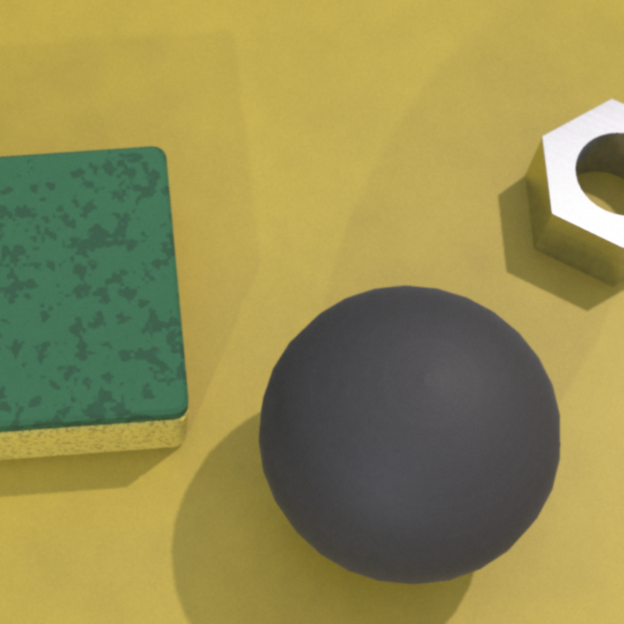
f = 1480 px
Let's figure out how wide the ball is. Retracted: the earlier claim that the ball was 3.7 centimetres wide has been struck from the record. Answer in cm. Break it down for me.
Depth ≈ 31.9 cm
Opposite edges: (260, 420), (559, 449)
Size in the image = √((559 − 260)² + (449 − 420)²) = 300 px
Physical size = depth × size in the image ÷ focal length = 31.9 × 300 ÷ 1480 = 6.5 cm
